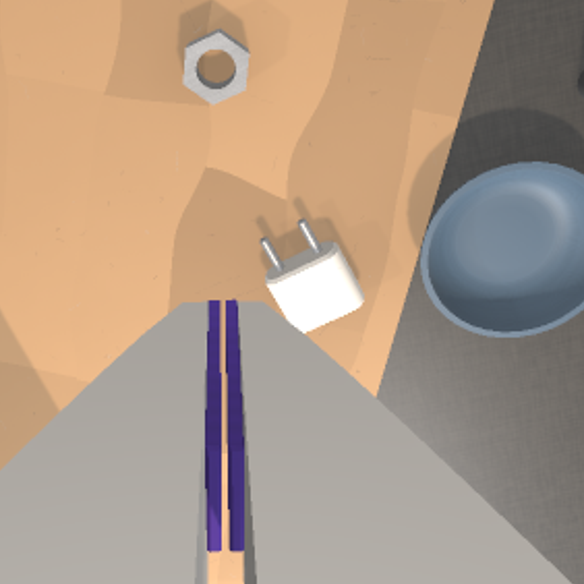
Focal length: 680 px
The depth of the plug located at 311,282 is 30.9 centimeters.
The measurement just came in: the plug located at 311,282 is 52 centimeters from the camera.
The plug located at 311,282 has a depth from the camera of 52 centimeters.
